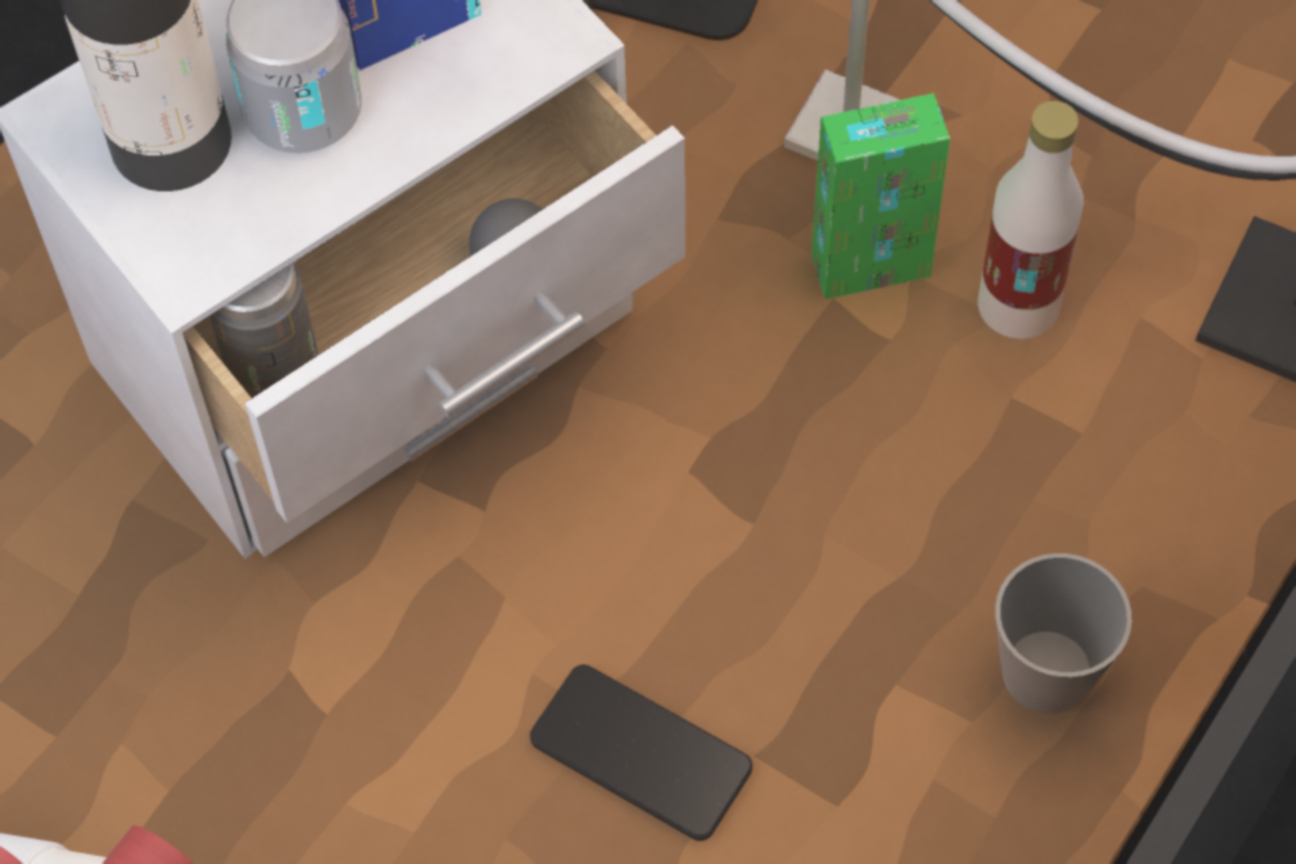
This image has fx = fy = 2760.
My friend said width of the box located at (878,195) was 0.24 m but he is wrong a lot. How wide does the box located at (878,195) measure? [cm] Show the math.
Distance from the camera ≈ 192.9 cm
Opposite edges: (815, 192), (940, 200)
Size in pixels = √((940 - 815)² + (200 - 192)²) = 125 px
True size = distance from the camera · size in pixels / focal length = 192.9 · 125 / 2760 = 8.7 cm
